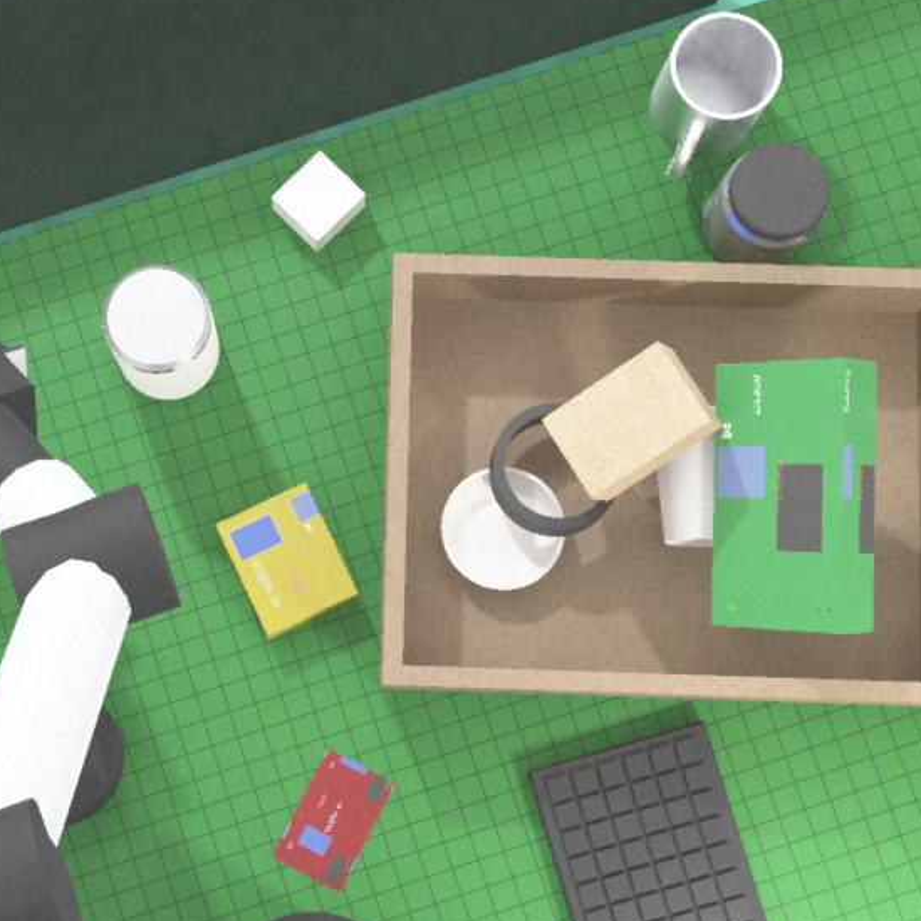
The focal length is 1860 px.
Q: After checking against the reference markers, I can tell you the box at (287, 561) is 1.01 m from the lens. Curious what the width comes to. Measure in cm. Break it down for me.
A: Distance from the camera = 101.0 cm (your figure)
Opposite edges: (242, 581), (331, 539)
Size in the image = √((331 - 242)² + (581 - 539)²) = 98 px
Real size = distance from the camera · size in the image / focal length = 101.0 · 98 / 1860 = 5.3 cm
